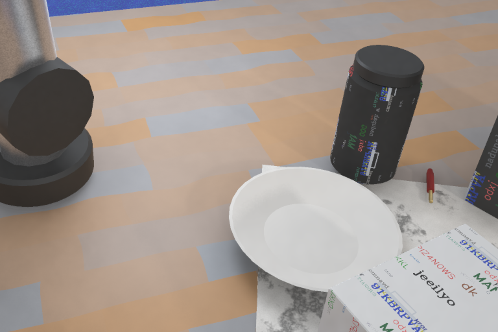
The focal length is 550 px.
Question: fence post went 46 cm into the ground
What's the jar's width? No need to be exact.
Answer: about 7 cm

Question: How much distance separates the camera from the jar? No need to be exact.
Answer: about 53 cm

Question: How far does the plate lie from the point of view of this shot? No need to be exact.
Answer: about 53 cm

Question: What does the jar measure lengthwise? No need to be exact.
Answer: about 15 cm

